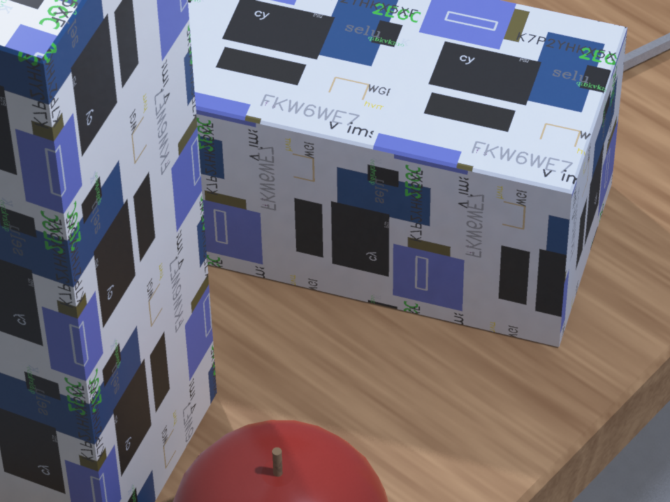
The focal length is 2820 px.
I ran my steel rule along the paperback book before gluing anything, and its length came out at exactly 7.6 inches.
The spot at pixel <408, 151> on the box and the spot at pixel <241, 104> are 2 inches apart.
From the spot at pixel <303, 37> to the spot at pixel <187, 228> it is 4 inches.
